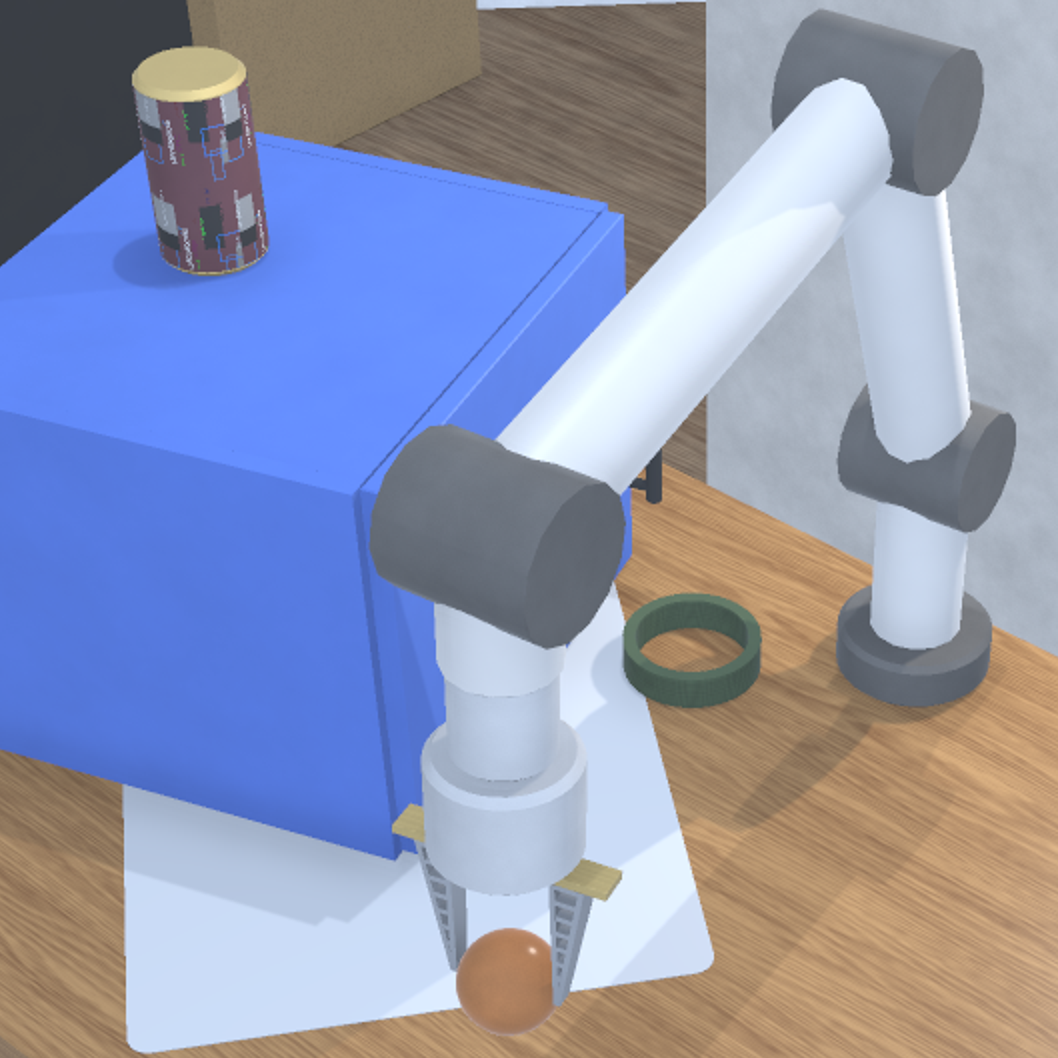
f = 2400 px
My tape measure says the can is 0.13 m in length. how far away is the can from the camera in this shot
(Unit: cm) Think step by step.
Real size = 13.0 cm (from the question)
Edges: (185, 49), (217, 274)
Apparent size = √((217 - 185)² + (274 - 49)²) = 227 px
Depth = focal length × real size / apparent size = 2400 × 13.0 / 227 = 137.4 cm
